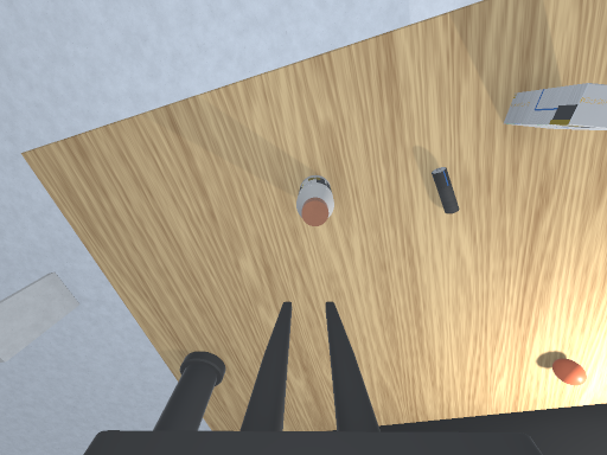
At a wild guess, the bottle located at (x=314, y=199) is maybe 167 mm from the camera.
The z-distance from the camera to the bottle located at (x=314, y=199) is 267 mm.
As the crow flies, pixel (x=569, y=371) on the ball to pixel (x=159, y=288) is 747 mm.
